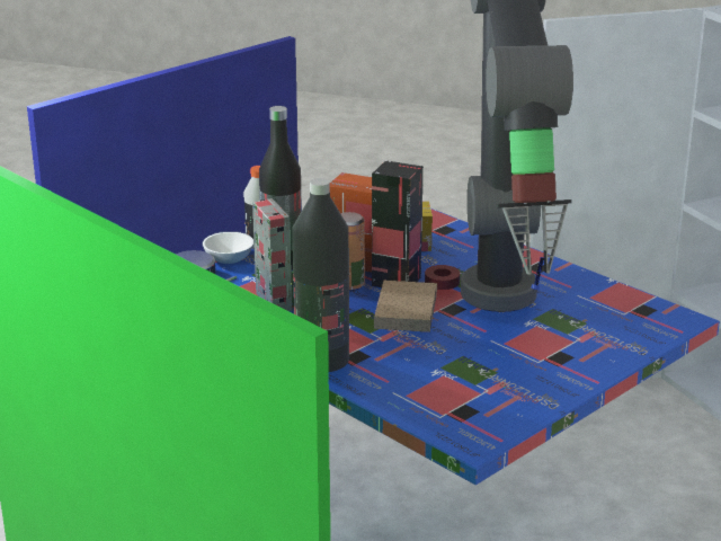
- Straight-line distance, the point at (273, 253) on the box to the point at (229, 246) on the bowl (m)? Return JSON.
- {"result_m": 0.29}
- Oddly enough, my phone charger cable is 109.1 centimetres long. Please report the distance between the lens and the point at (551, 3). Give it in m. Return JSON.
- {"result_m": 5.09}
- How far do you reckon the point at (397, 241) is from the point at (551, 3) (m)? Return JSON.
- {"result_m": 2.97}
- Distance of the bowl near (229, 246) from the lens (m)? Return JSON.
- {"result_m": 2.54}
